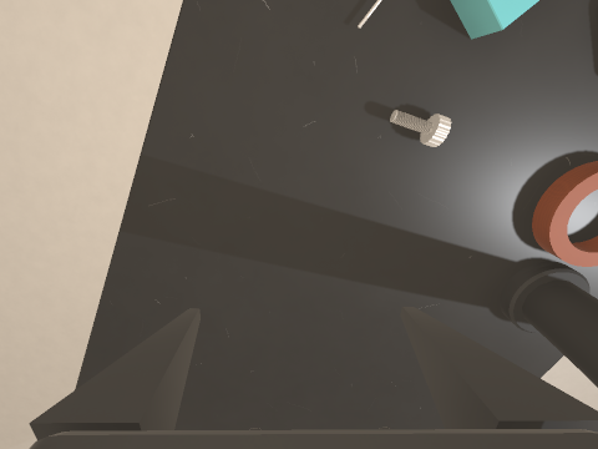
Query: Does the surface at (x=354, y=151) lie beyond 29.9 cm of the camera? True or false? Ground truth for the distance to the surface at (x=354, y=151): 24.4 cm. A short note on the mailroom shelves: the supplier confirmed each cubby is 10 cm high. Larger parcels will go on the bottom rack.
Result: false
